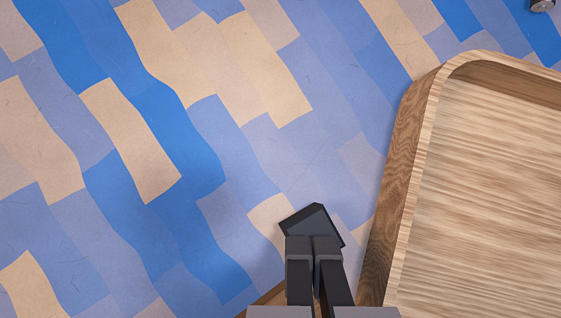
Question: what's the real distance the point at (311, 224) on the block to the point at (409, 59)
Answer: roughly 3.9 inches

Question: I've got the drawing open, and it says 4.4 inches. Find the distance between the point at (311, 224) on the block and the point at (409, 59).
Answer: Using the given value, 4.4 inches.

